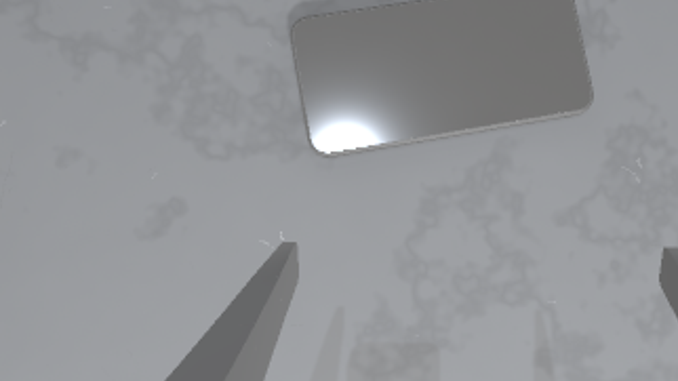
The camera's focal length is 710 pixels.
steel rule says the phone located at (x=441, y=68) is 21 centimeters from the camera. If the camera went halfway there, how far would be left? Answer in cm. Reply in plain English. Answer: It works out to 10.5 centimeters.
